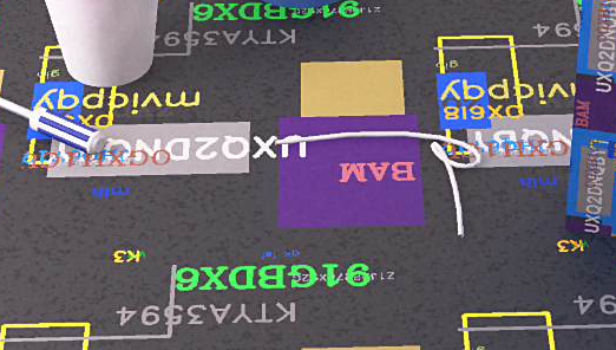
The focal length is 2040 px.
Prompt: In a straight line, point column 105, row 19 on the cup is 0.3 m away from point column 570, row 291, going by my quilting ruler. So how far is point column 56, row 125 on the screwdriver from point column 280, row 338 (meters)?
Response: 0.2 m

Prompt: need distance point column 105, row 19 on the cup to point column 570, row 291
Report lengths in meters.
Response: 0.3 m

